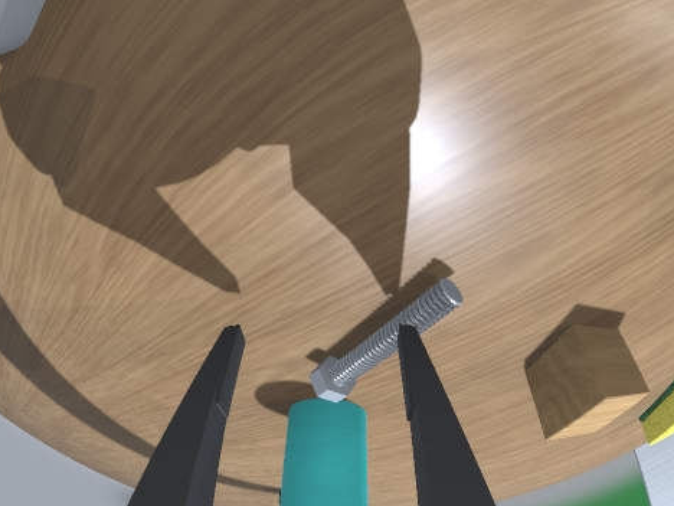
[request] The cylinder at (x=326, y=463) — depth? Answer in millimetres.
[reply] 129 mm.
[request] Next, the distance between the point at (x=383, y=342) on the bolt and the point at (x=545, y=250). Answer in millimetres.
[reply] Around 60 mm, point to point.
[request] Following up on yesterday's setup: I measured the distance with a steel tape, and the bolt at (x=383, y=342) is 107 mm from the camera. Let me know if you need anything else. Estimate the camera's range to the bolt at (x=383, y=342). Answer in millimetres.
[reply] According to the information above, 107 mm.
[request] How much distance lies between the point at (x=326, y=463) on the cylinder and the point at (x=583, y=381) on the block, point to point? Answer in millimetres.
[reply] It comes to 116 mm.
